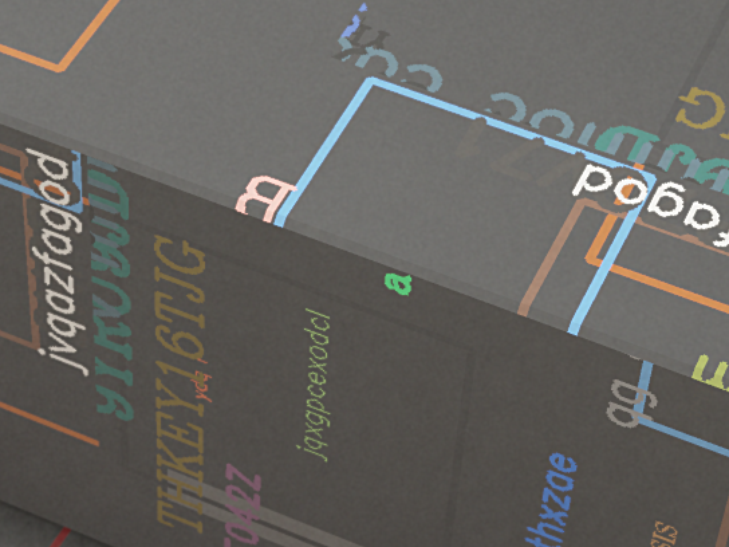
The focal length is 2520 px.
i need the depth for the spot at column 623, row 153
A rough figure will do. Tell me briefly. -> Depth: 26cm.
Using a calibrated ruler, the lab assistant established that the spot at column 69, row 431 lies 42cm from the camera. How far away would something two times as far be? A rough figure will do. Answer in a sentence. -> That comes to 84cm.
